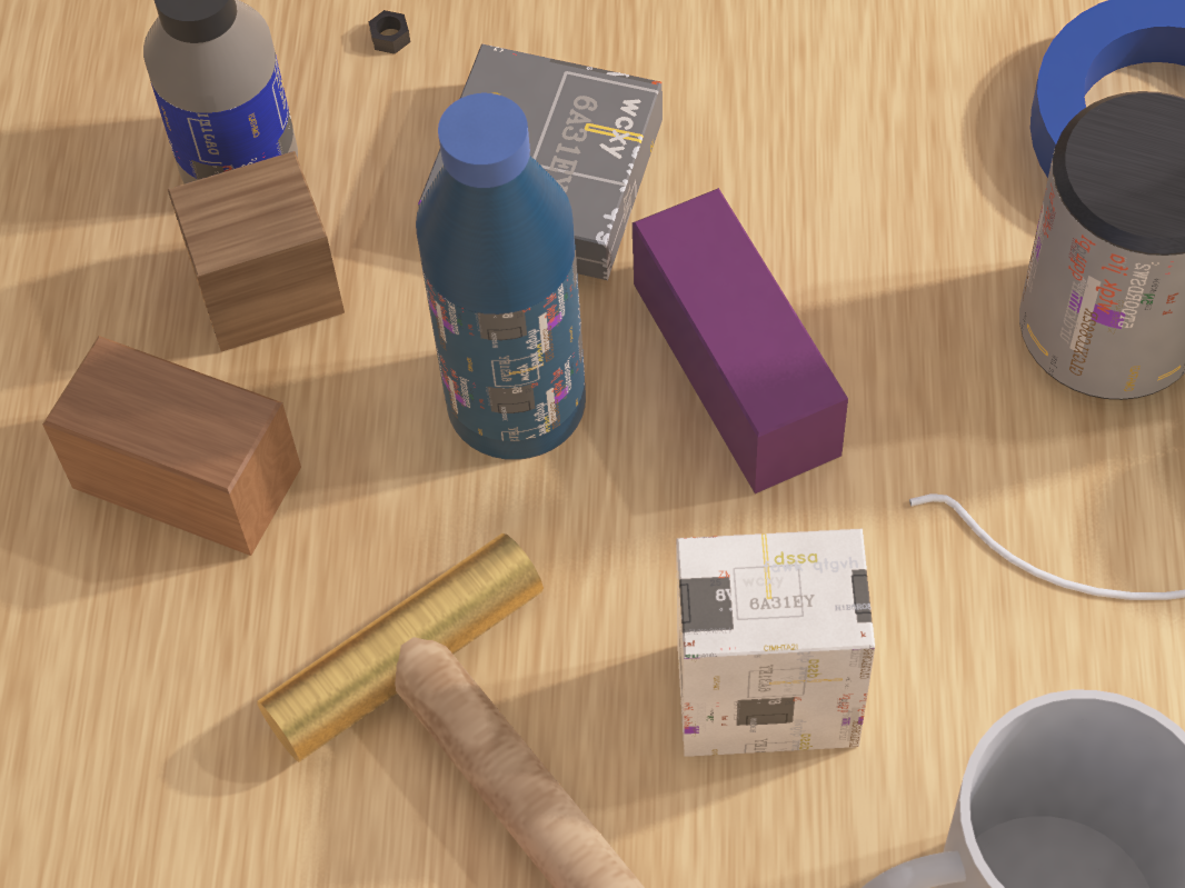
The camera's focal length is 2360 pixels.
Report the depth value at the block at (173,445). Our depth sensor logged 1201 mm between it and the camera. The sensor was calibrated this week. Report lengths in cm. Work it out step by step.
Depth = 120.1 cm (from the question)
No estimate is needed, so the answer is 120.1 cm.
